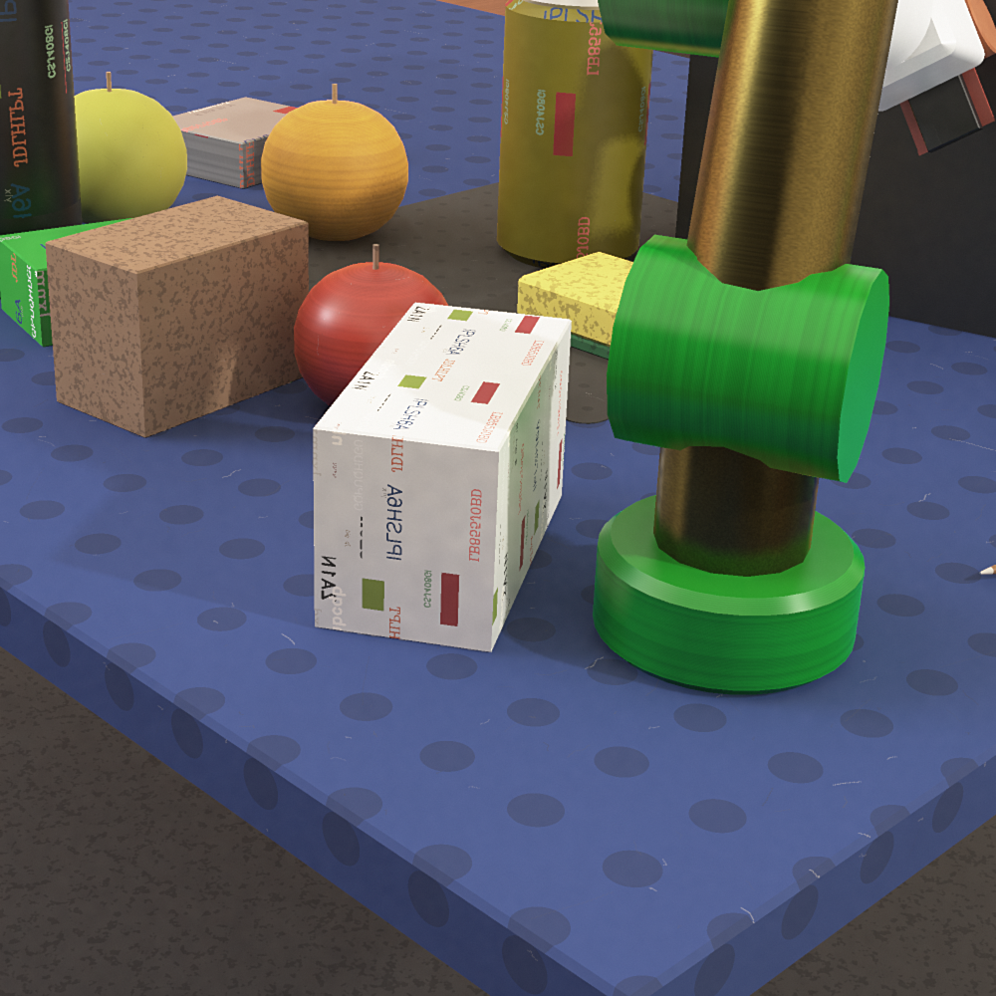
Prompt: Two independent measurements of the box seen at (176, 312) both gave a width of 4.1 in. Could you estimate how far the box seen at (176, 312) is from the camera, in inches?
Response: about 27 in

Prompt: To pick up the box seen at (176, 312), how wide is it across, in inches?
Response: 4.1 in

